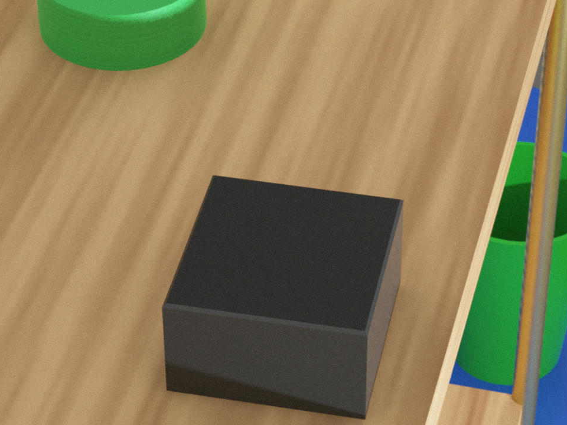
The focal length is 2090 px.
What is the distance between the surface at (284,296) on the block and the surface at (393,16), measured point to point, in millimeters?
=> Around 161 mm.
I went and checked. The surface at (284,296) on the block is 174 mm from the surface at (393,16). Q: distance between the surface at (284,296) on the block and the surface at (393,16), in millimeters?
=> 174 mm.
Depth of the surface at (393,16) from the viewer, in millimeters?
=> Around 665 mm.
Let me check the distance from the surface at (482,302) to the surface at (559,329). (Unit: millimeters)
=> Around 56 mm.
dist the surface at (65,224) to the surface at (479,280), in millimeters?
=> Around 601 mm.
